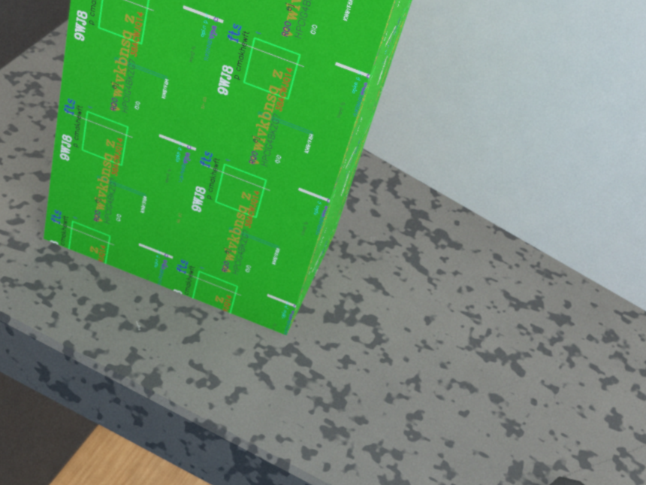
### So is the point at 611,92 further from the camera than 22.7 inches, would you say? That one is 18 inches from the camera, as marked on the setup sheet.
nope

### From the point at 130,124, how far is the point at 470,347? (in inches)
6.1 inches

